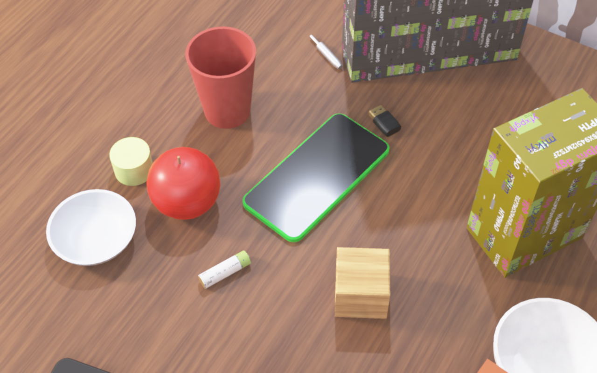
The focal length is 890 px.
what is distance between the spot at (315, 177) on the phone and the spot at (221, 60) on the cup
Roughly 16.2 centimeters.
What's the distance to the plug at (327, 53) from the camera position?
99.7 centimeters, roughly.
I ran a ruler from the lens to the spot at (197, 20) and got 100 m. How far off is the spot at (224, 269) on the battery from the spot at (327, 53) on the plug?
approx 29.8 centimeters
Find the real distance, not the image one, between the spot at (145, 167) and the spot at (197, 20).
Just about 23.1 centimeters.
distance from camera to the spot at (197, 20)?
About 104.1 centimeters, going by the photo. Is 100 m a typo?
